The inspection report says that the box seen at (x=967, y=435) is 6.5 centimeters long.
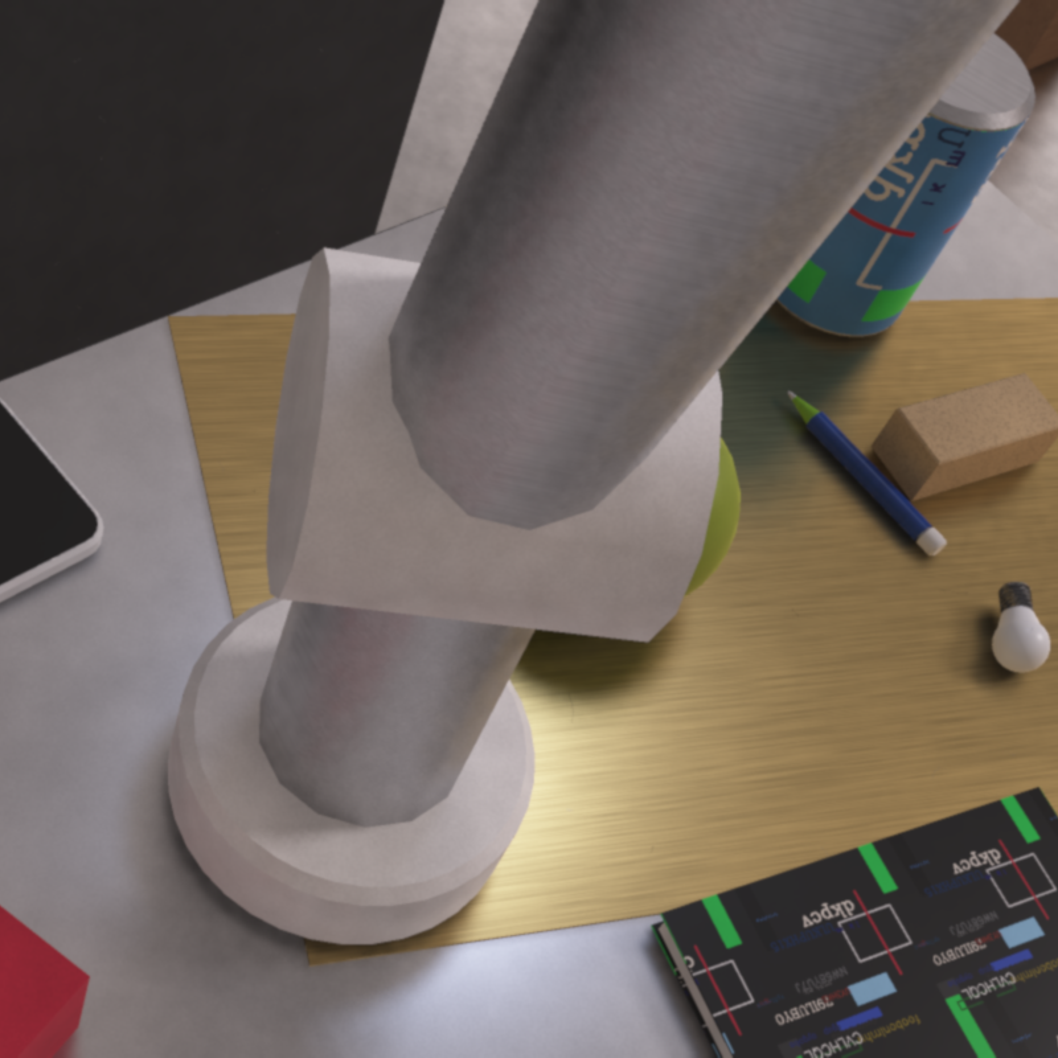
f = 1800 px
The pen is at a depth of 61.1 centimeters.
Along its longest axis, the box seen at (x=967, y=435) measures 6.5 centimeters.
